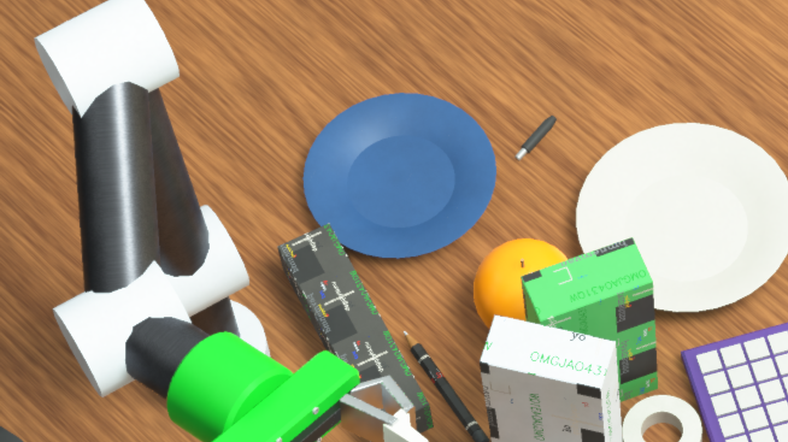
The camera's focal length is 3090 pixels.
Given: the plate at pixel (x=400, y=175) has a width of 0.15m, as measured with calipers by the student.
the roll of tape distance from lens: 2.3m
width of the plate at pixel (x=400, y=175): 0.15m
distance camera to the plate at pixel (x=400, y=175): 2.42m
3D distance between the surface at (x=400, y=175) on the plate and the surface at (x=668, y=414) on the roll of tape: 0.3m
